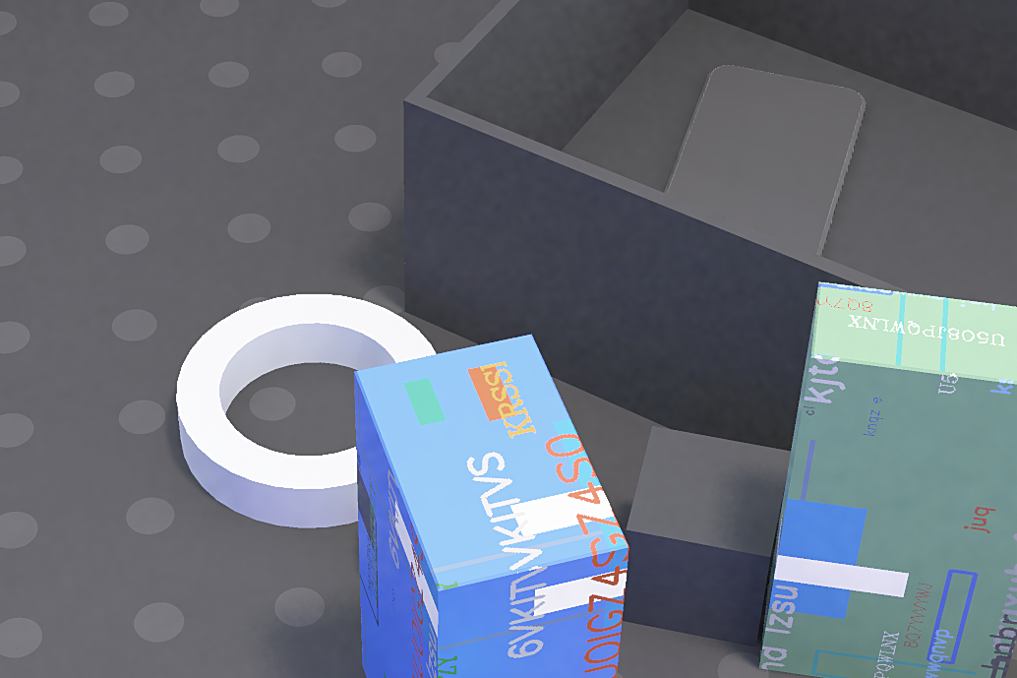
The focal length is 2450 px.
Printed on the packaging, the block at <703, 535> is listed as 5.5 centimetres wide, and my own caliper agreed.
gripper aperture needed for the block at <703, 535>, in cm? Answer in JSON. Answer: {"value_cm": 5.5}
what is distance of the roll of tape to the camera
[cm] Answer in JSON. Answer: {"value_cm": 103.5}
